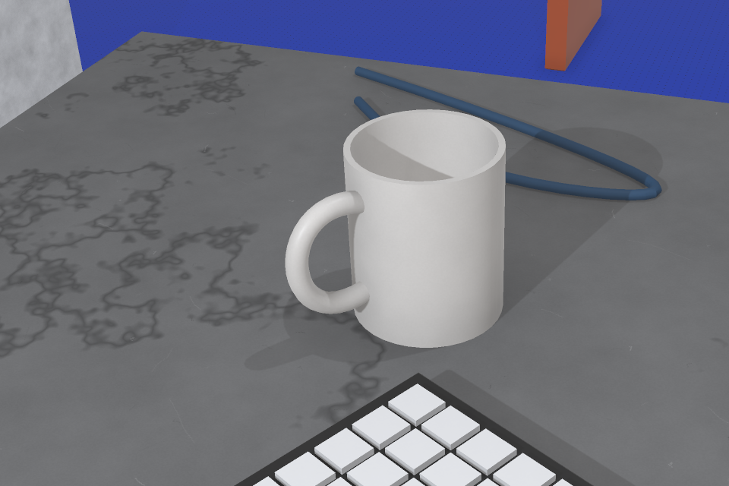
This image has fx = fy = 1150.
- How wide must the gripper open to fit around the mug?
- 9.3 cm
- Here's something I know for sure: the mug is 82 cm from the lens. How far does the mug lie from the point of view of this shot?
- 82 cm
